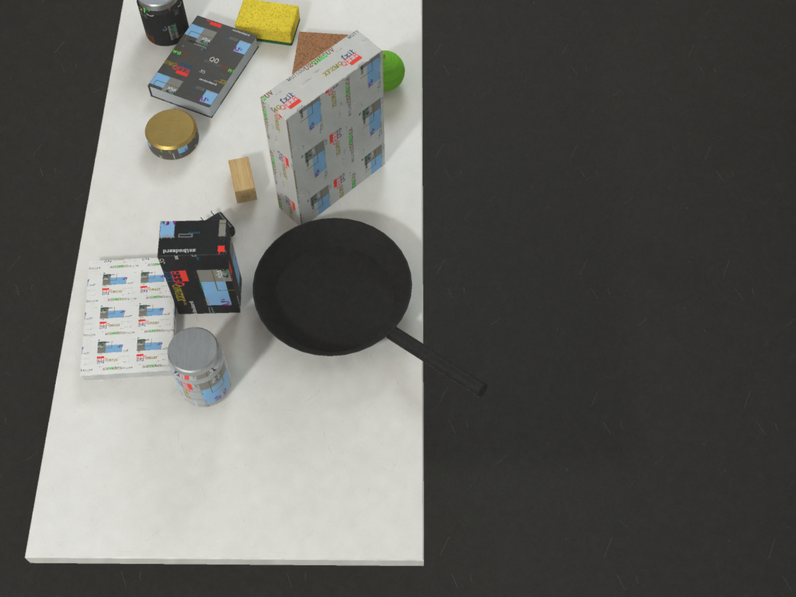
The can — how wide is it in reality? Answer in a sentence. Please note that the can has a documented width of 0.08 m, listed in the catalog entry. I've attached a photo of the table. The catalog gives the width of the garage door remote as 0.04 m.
In reality, the can is 0.08 m wide.
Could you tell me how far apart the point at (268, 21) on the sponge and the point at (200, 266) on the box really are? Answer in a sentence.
The vector from the point at (268, 21) on the sponge to the point at (200, 266) on the box has a length of 0.55 m.
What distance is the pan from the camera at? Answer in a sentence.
In camera coordinates, the pan has a depth of 1.62 m.
